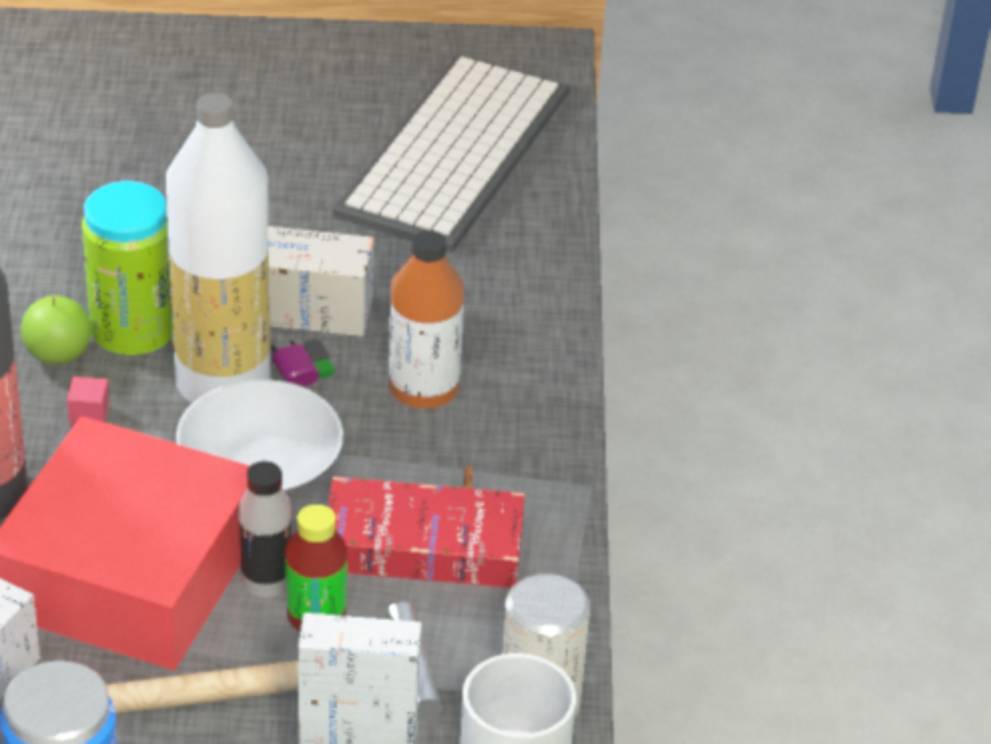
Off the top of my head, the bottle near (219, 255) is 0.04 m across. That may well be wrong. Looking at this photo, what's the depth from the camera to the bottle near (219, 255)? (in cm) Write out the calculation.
True size ≈ 8.4 cm
Opposite edges: (171, 249), (267, 244)
Size in pixels = √((267 - 171)² + (249 - 244)²) = 96 px
Focal length ≈ 2680 px
Distance from the camera = focal length · true size / size in pixels = 2680 · 8.4 / 96 = 234.5 cm
